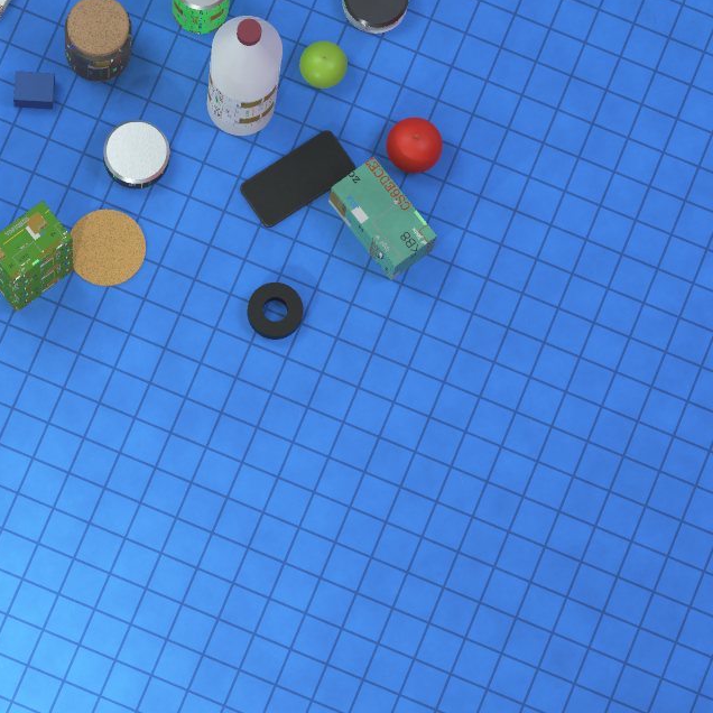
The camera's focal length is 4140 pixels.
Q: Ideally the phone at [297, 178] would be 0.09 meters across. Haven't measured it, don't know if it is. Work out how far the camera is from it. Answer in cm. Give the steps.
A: True span ≈ 6.7 cm
Edge pixels: (284, 157), (312, 200)
Span in the image = √((312 - 284)² + (200 - 157)²) = 51 px
Depth = focal length × true span / span in the image = 4140 × 6.7 / 51 = 543.9 cm
